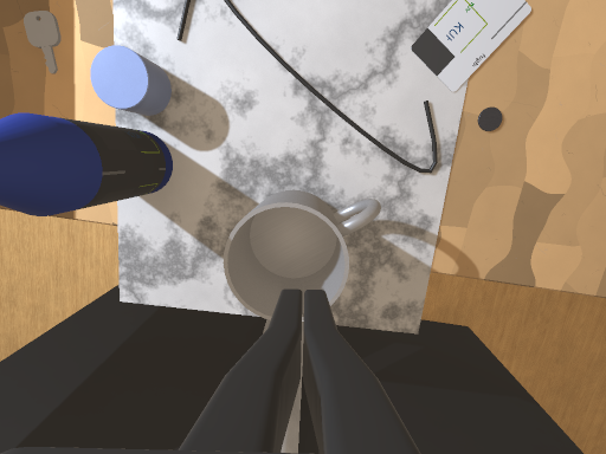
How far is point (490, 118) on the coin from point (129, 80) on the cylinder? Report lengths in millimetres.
299 mm.
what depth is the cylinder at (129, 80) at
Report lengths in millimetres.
247 mm.
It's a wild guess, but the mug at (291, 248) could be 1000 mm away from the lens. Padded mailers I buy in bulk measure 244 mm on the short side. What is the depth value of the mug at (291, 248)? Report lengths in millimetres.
309 mm.
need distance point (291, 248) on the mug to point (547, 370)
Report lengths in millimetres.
1132 mm.
